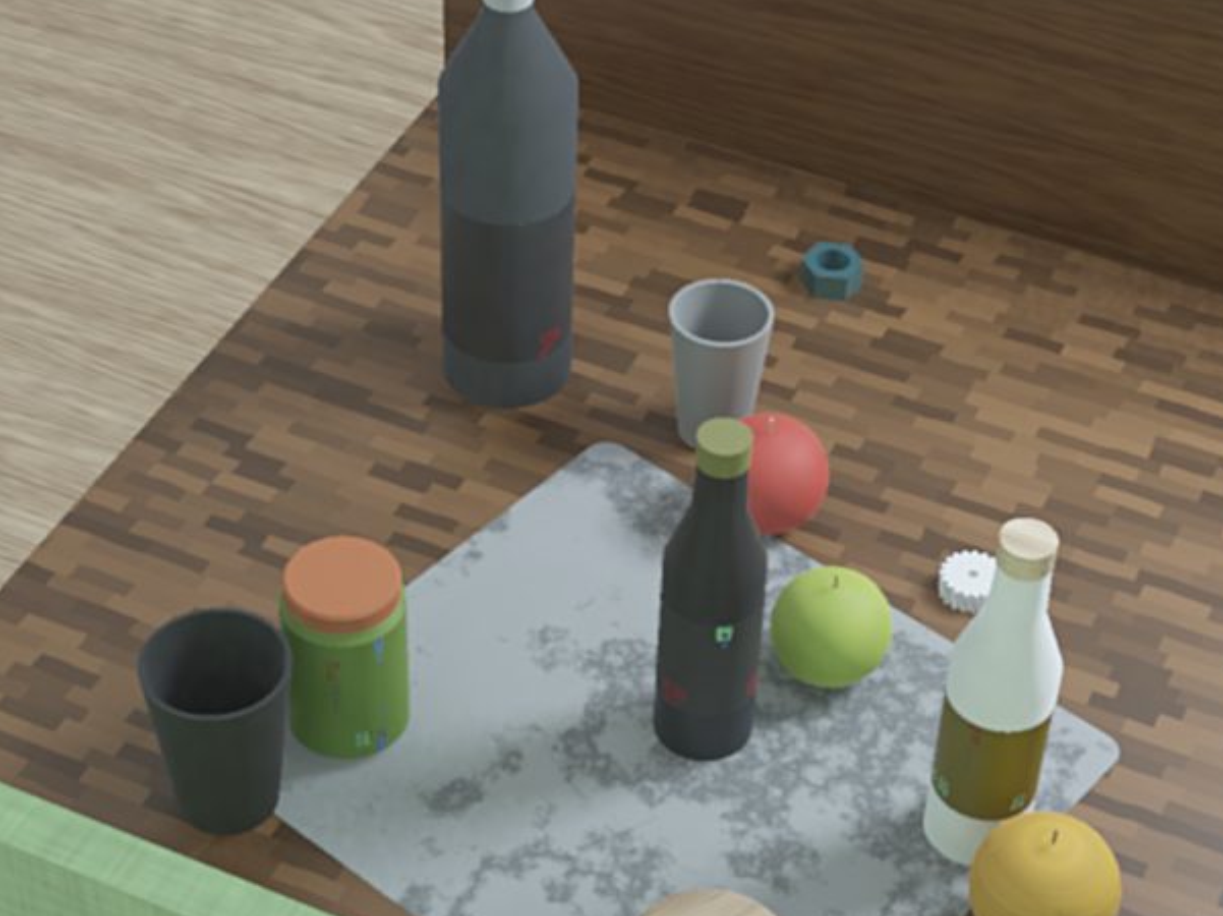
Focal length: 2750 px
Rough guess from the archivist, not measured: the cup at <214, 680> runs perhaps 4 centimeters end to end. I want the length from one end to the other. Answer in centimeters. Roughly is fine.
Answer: 13 centimeters
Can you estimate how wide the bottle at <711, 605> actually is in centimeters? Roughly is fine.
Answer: 6 centimeters
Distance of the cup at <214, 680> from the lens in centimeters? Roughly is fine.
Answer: 158 centimeters
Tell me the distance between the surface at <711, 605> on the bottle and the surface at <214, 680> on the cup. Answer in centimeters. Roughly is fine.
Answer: 29 centimeters
